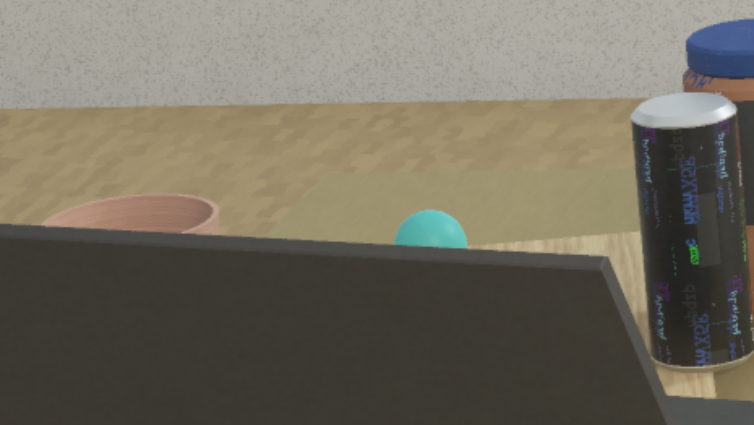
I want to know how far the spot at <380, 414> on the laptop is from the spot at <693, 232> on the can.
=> 0.35 metres.
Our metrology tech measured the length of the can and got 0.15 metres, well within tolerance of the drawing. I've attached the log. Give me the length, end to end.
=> 0.15 metres.
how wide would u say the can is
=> 0.06 metres.
